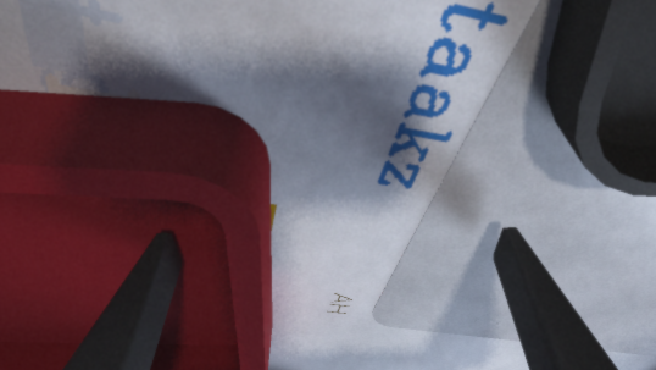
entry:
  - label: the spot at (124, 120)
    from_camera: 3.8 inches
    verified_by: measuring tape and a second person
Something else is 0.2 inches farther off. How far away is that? 4 inches
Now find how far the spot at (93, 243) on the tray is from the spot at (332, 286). 2.8 inches
